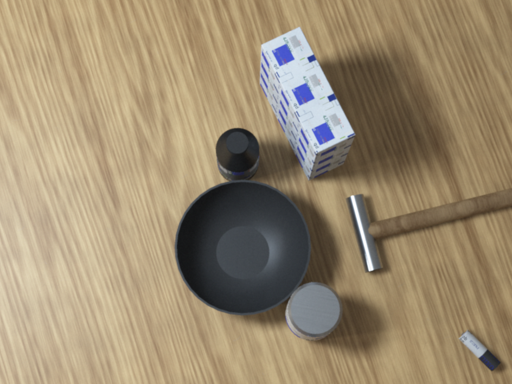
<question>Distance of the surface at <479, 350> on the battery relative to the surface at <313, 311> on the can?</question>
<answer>I'd say 0.26 m.</answer>
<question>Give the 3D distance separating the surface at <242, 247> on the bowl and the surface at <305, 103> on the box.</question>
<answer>Around 0.28 m.</answer>
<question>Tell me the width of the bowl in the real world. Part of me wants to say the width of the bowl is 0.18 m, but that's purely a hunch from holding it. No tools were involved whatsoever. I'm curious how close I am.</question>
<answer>My estimate is 0.19 m.</answer>
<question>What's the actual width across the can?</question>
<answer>Maybe 0.08 m.</answer>
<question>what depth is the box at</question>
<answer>About 1.67 m.</answer>
